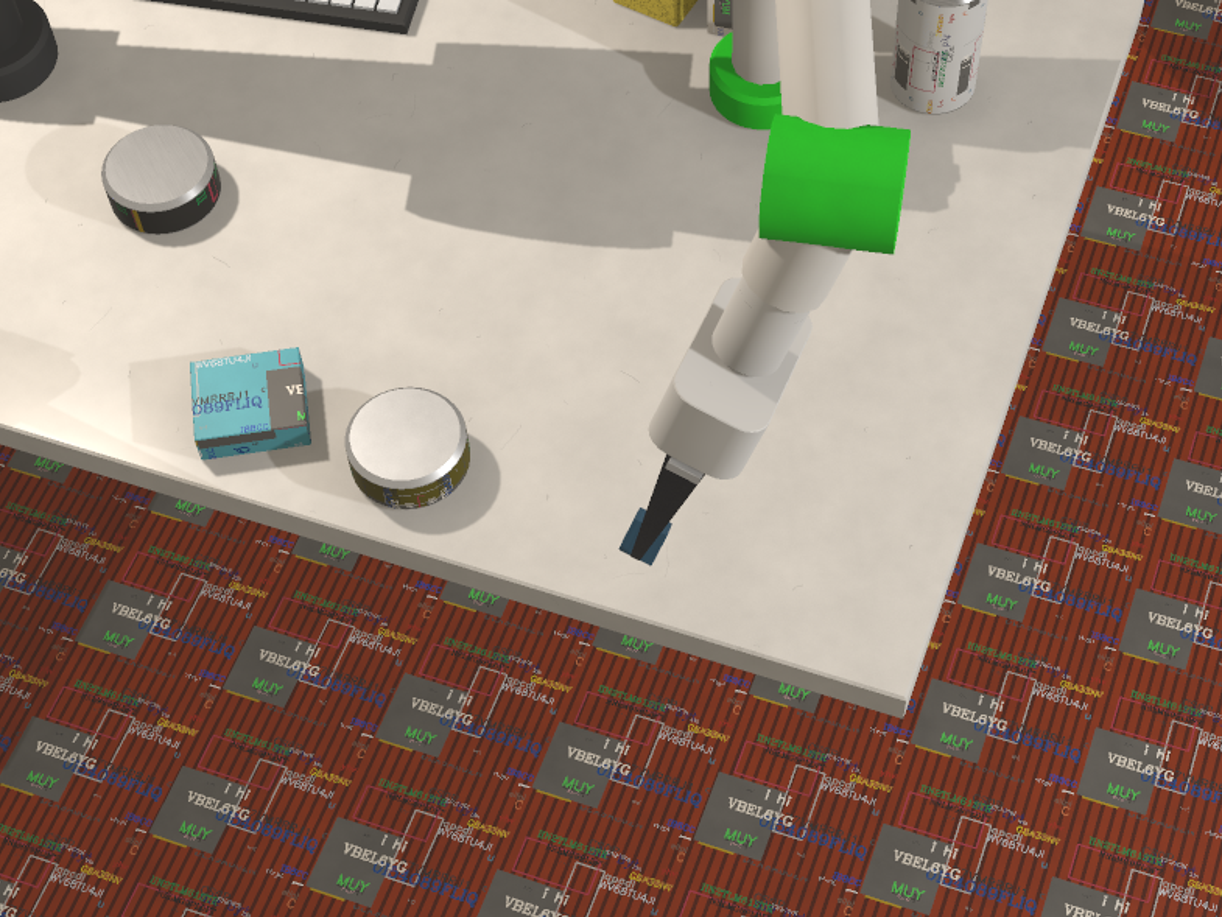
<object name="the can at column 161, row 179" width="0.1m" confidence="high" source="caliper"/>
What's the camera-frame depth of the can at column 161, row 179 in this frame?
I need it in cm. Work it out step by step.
Physical span = 10.0 cm (from the question)
Opposite edges: (107, 197), (214, 162)
Apparent span = sqrt((214 - 107)^2 + (197 - 162)^2) = 113 px
Focal length: about 2190 px
Depth = focal length * physical span / apparent span = 2190 * 10.0 / 113 = 193.8 cm
